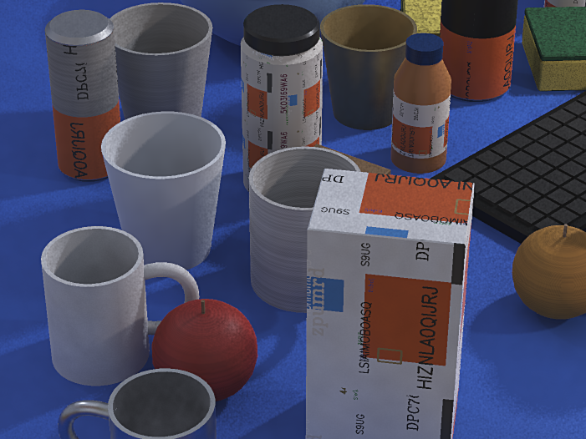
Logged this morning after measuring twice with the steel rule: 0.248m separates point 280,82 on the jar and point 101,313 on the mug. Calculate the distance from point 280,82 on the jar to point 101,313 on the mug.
0.248m.

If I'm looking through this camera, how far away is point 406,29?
1.404m.

